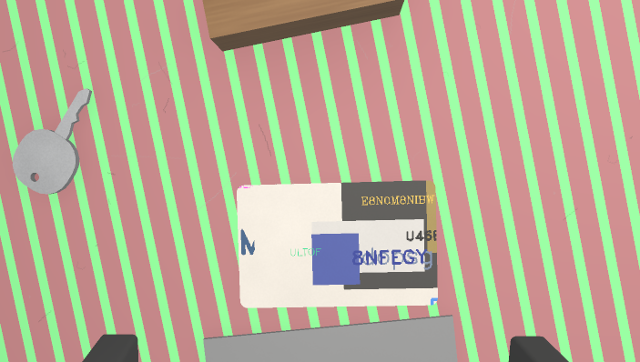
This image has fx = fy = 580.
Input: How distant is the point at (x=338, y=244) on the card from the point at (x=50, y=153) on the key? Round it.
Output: 5in
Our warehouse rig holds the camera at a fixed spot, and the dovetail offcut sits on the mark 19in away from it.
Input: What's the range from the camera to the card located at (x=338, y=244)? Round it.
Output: 10in
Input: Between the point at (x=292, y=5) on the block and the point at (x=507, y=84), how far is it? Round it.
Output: 4in
